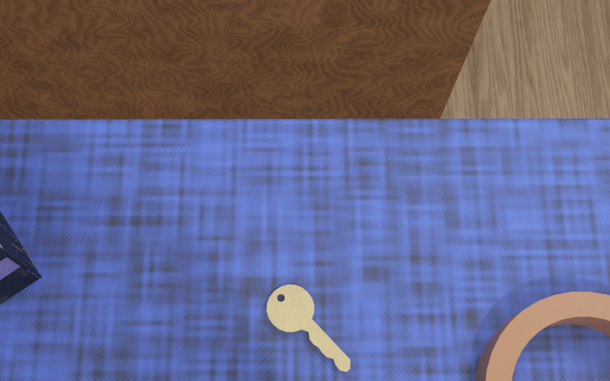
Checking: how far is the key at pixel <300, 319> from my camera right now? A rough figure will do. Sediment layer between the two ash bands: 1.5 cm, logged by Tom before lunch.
Looks like 40 cm.
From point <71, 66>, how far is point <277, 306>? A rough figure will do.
They're about 85 cm apart.
